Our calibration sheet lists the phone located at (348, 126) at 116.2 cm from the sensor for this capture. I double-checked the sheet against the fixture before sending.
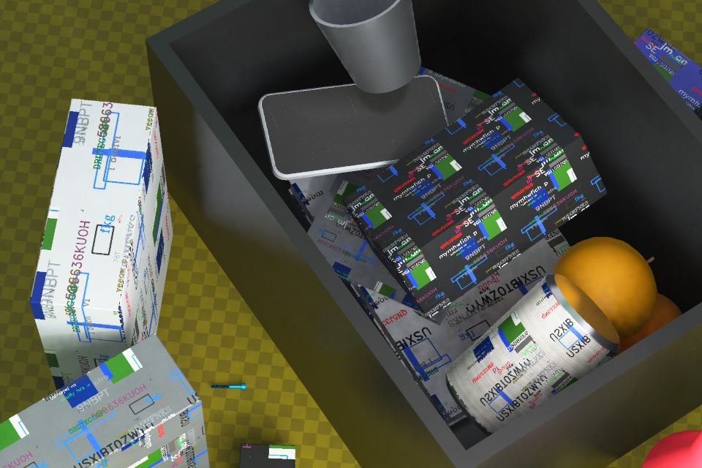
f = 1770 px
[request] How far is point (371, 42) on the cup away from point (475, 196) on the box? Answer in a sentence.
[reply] It comes to 11.9 cm.
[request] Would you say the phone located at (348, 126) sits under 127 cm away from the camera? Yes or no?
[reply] Yes
